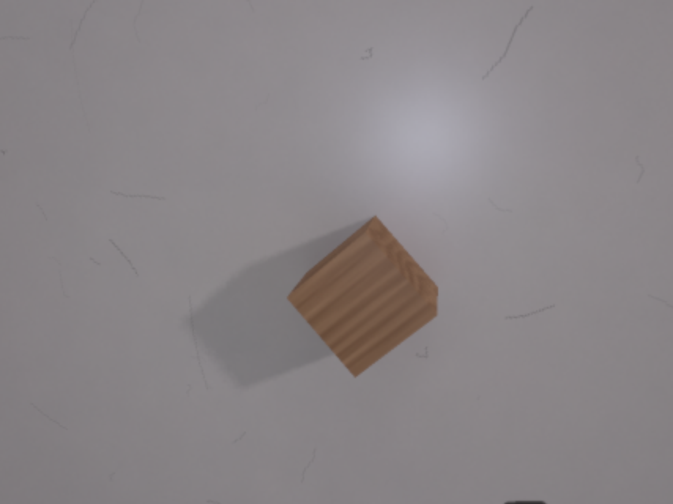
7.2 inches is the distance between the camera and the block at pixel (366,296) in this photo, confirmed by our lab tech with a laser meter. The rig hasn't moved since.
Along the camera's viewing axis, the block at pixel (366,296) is 7.2 inches out.
